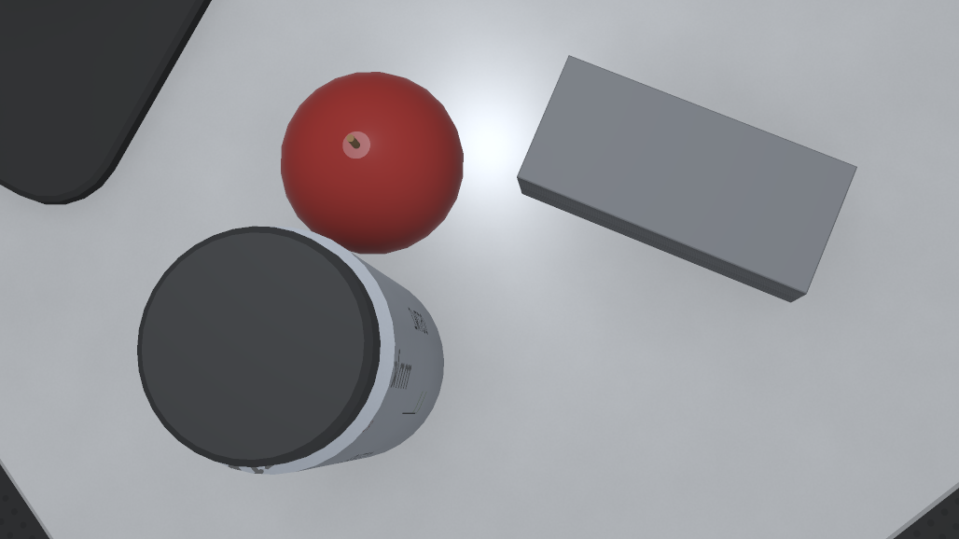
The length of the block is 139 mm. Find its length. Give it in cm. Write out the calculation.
True span = 13.9 cm (your figure)
No estimate is needed, so the answer is 13.9 cm.
